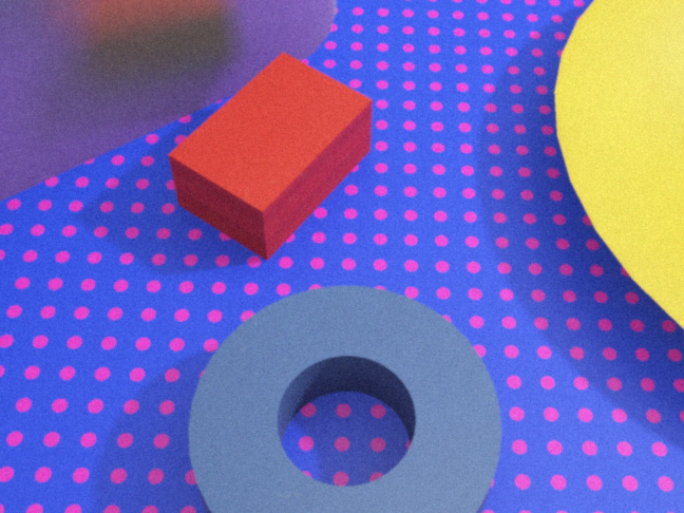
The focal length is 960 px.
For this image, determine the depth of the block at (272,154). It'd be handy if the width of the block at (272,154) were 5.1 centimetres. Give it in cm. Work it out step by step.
True size ≈ 4.0 cm
Endpoints: (224, 105), (325, 198)
Apparent size = √((325 - 224)² + (198 - 105)²) = 137 px
Depth = focal length · true size / apparent size = 960 · 4.0 / 137 = 28.0 cm
